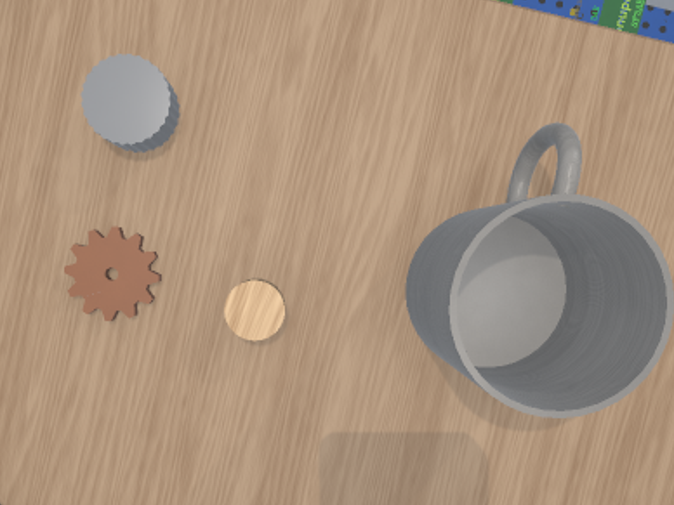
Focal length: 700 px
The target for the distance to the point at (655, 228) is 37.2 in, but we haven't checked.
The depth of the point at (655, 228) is 15.8 in.
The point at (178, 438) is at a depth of 15.2 in.
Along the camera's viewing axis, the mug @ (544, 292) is 15.5 in out.
